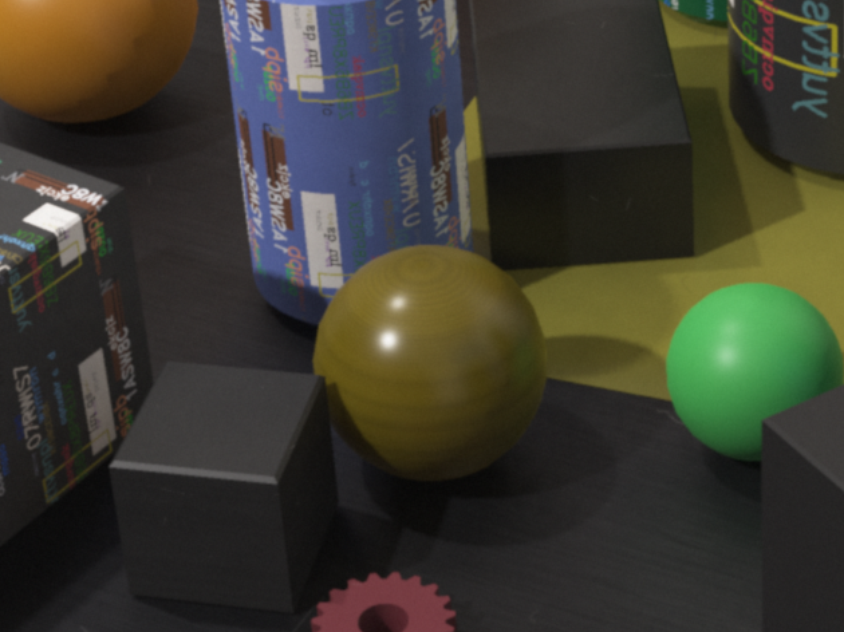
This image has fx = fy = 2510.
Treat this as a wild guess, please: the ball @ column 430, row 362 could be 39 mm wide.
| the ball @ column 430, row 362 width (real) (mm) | 53 |
